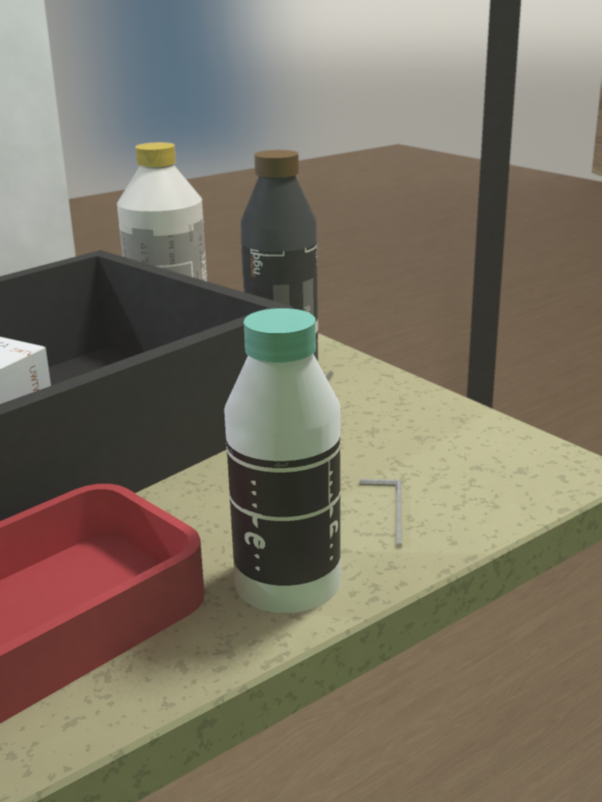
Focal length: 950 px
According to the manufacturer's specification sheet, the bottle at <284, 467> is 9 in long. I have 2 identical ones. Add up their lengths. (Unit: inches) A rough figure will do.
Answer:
18 in
